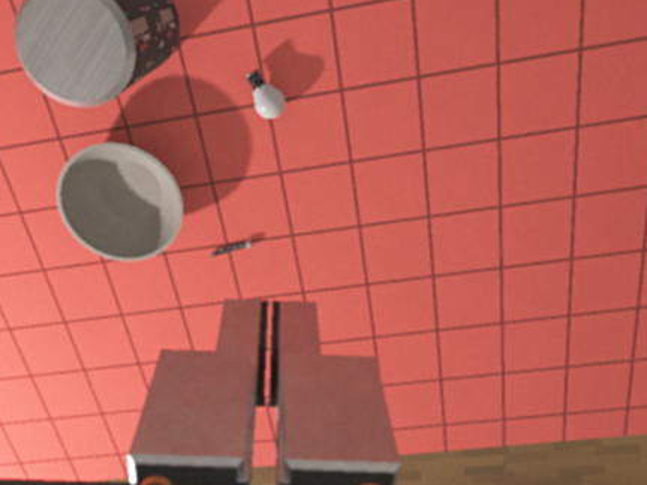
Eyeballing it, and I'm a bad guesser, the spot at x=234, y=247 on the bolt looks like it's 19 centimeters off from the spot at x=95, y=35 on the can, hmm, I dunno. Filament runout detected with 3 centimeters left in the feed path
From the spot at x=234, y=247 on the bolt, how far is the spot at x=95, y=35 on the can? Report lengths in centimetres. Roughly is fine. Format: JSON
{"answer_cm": 22}
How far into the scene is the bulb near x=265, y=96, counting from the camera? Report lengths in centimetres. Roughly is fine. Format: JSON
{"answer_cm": 41}
